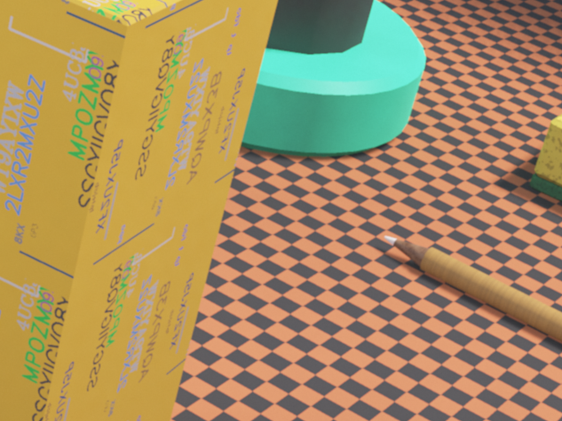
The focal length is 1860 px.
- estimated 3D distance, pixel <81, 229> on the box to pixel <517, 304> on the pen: 11.3 inches
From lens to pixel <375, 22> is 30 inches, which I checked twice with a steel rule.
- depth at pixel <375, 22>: 30 inches
